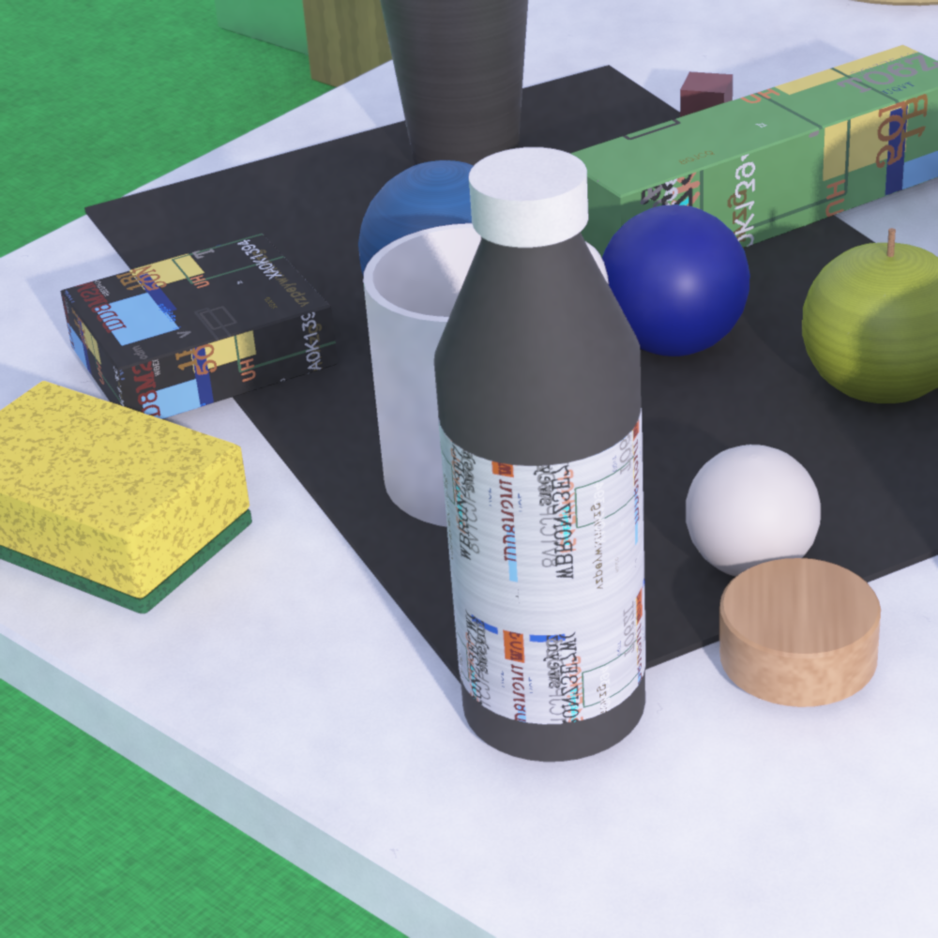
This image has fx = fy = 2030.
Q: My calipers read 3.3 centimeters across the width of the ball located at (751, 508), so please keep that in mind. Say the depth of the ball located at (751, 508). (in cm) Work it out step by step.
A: Real span = 3.3 cm (given)
Edge pixels: (688, 525), (816, 488)
Span in pixels = √((816 − 688)² + (525 − 488)²) = 133 px
Distance from the camera = focal length × real span / span in pixels = 2030 × 3.3 / 133 = 50.4 cm
